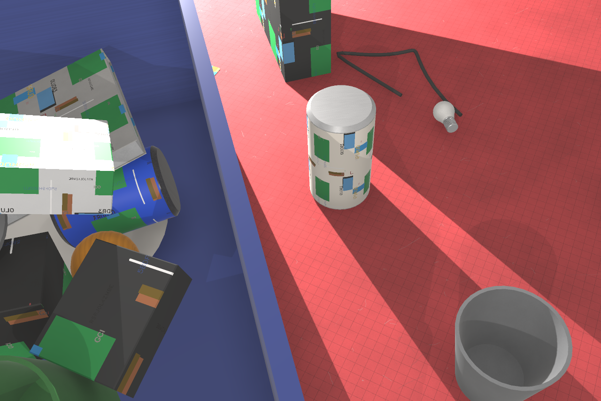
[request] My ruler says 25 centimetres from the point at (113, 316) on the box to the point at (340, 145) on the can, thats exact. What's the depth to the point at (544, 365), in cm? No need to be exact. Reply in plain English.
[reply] That's 44 centimetres.
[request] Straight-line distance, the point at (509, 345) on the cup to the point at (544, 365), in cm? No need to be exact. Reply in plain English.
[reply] It comes to 4 centimetres.
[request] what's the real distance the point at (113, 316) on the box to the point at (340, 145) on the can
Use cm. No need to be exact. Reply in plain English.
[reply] 25 centimetres
